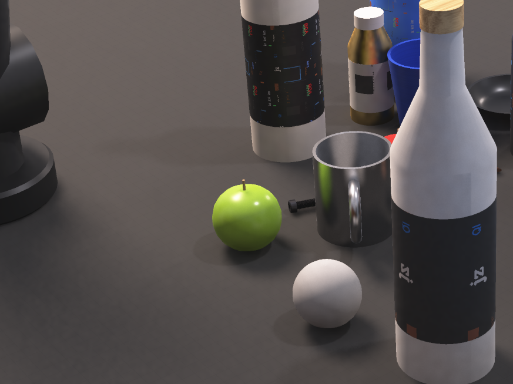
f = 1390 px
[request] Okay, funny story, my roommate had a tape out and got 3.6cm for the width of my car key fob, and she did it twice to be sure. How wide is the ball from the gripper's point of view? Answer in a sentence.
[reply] The span of the ball from edge to edge is 5.5cm.
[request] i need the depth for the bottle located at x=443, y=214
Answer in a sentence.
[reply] The depth at the bottle located at x=443, y=214 is 99.2cm.
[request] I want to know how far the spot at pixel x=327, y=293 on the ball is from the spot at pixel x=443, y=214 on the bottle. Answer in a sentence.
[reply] The vector from the spot at pixel x=327, y=293 on the ball to the spot at pixel x=443, y=214 on the bottle has a length of 15.5cm.
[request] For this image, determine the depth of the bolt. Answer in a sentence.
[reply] The camera sees the bolt at a depth of 131.2cm.
